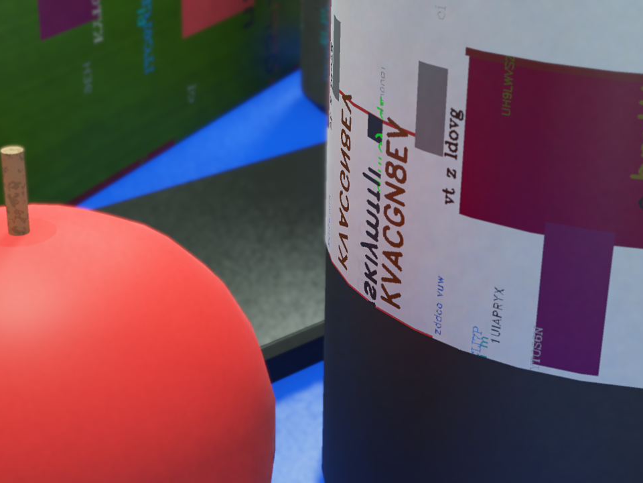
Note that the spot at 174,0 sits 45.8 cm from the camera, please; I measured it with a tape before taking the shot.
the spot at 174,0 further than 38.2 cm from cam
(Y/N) Y
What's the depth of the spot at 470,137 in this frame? about 20.5 cm
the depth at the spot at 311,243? about 37.1 cm
